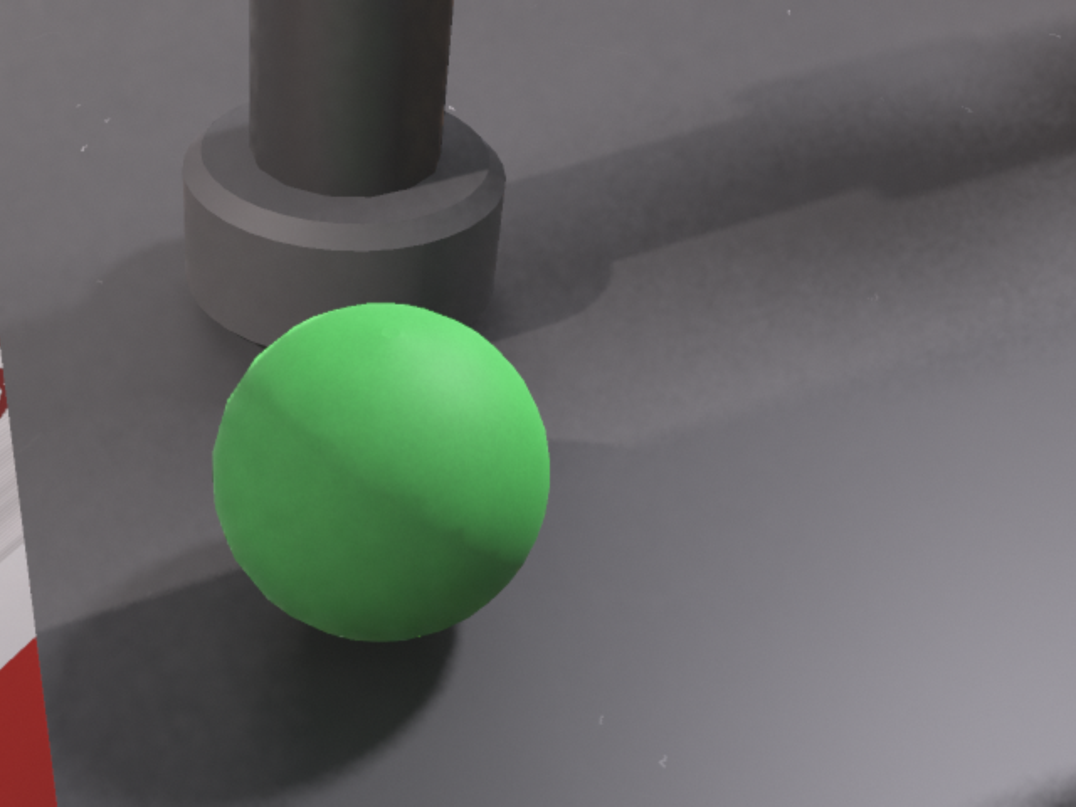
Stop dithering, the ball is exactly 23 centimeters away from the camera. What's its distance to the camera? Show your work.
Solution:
Distance from the camera = 23.0 cm (given)
Answer: 23.0 cm
